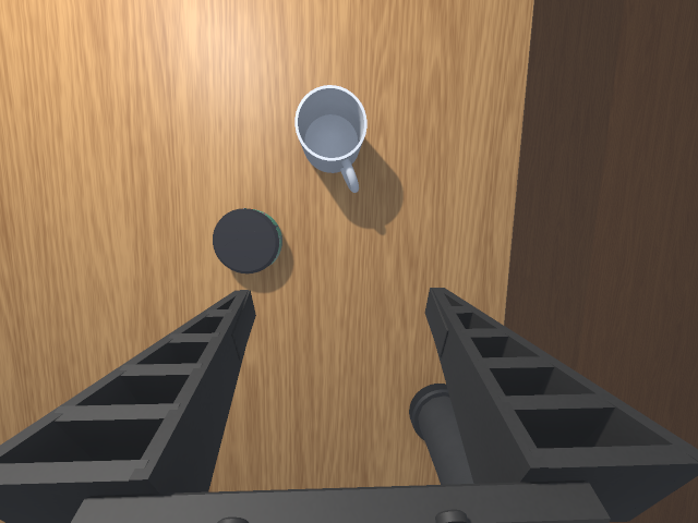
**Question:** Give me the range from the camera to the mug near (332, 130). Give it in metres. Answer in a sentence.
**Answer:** The camera sees the mug near (332, 130) at a depth of 0.4 m.

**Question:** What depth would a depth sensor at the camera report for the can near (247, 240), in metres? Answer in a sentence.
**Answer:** The camera is separated from the can near (247, 240) by 0.383 m.

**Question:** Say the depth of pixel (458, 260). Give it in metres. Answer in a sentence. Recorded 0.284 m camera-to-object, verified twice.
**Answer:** The camera sees pixel (458, 260) at a depth of 0.284 m.

